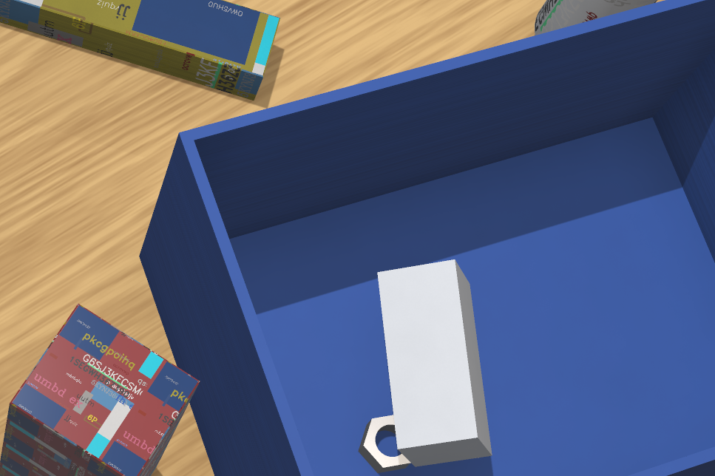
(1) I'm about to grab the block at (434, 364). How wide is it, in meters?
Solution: 0.06 m.
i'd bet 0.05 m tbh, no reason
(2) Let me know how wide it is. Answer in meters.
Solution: 0.06 m.
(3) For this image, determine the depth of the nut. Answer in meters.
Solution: 1.27 m.
